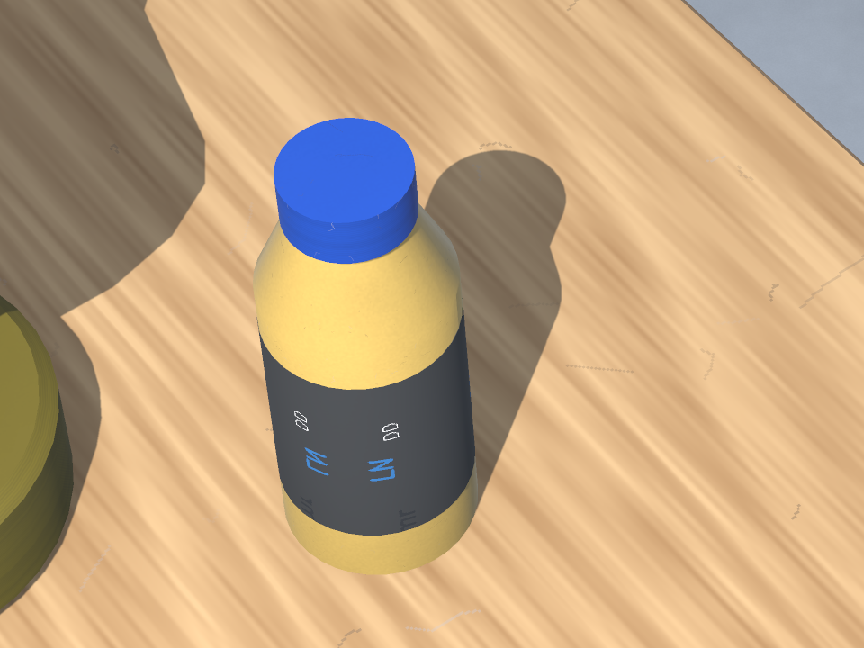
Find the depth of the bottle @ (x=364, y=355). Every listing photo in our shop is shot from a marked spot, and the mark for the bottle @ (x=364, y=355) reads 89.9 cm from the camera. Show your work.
Depth ≈ 89.9 cm, as given
There's nothing to calculate: the depth is 89.9 cm.
